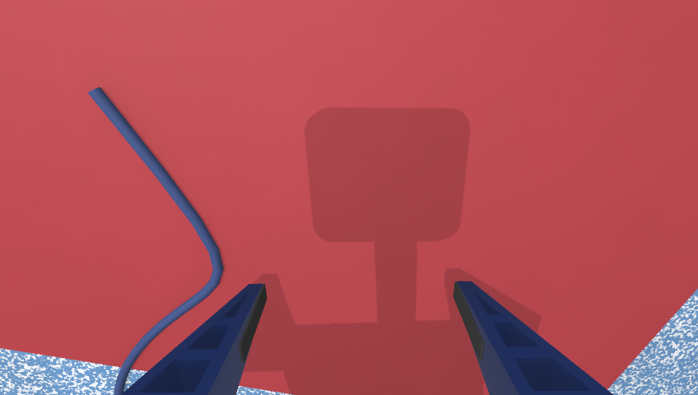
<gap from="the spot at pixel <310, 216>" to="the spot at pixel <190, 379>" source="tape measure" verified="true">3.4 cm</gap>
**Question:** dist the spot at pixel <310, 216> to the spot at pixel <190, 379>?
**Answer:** 3.4 cm

